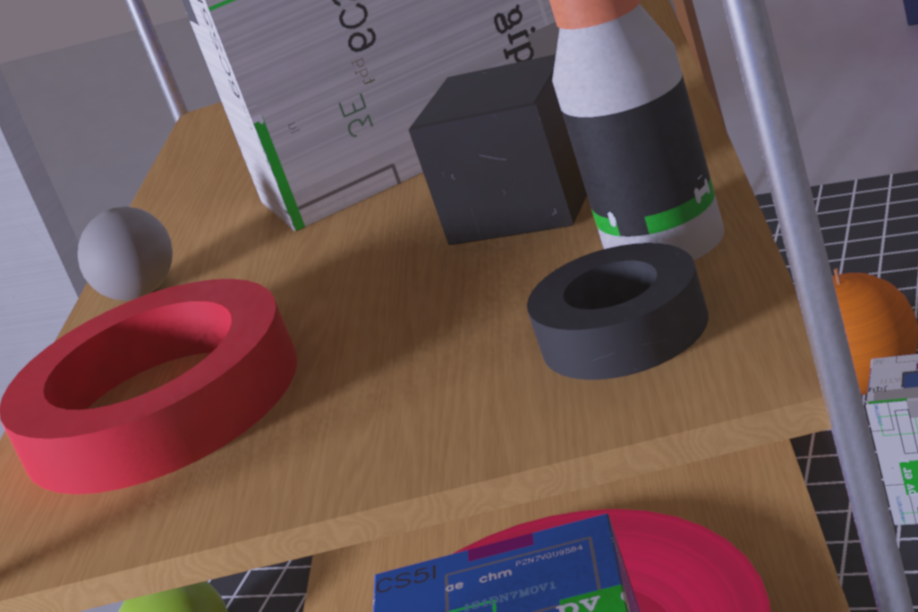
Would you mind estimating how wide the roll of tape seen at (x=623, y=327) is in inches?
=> 2.2 inches
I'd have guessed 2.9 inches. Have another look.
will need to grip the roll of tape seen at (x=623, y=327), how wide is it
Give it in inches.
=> 2.2 inches
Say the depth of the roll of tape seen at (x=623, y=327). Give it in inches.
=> 18.6 inches
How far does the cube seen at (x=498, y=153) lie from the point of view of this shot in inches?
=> 23.3 inches
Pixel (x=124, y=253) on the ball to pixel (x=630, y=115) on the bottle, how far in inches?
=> 9.9 inches
